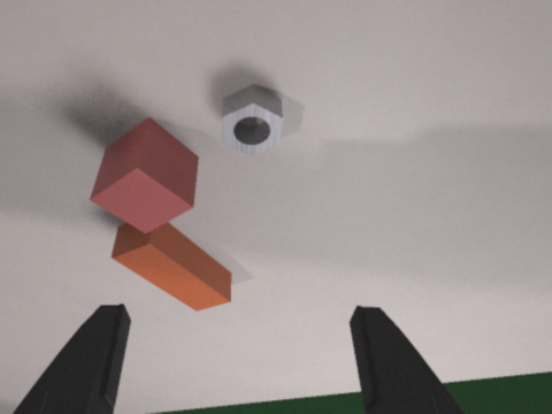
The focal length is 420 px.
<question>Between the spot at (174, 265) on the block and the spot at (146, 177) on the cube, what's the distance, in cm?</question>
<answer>My estimate is 8.7 cm.</answer>
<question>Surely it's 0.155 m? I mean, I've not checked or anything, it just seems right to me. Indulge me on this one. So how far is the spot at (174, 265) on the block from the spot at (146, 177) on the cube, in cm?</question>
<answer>About 8.7 cm.</answer>
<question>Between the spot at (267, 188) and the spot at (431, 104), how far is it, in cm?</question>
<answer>My estimate is 9.1 cm.</answer>
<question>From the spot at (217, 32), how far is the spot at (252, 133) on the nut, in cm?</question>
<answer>Close to 4.8 cm.</answer>
